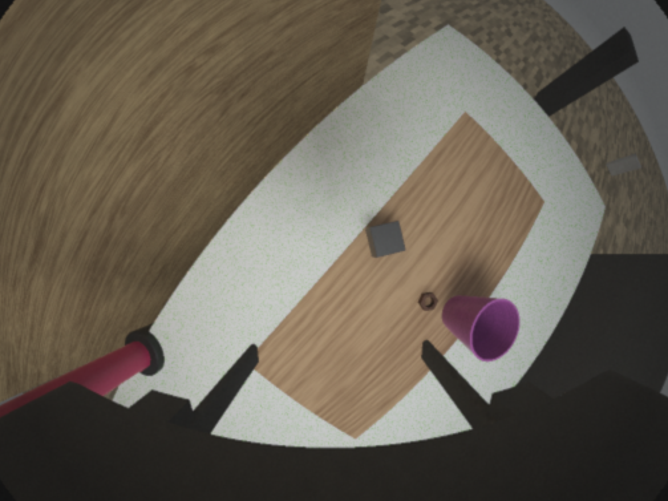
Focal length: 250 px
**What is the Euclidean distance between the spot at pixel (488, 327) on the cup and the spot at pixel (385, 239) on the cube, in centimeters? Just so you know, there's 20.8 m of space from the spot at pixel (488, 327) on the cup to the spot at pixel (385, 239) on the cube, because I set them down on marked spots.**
I think there's been a mix-up: it looks like 20.8 cm, not 20.8 m.

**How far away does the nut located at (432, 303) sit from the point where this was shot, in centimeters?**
36.1 cm

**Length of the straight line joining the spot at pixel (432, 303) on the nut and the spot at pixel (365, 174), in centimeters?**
22.1 cm

